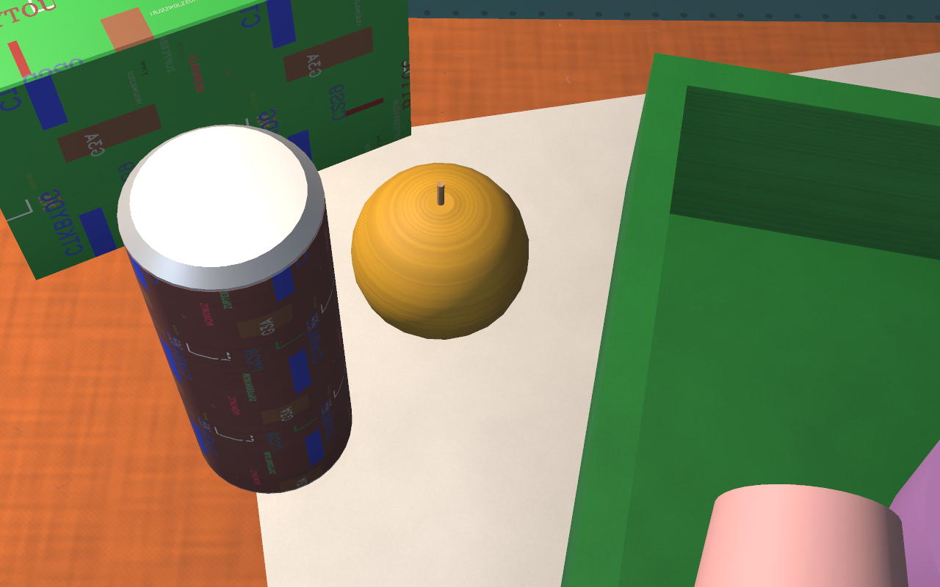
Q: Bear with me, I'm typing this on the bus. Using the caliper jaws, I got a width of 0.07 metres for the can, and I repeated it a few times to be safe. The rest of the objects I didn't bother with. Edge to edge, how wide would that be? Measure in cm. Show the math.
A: Actual size = 7.0 cm, as given
There's nothing to calculate: the width is 7.0 cm.
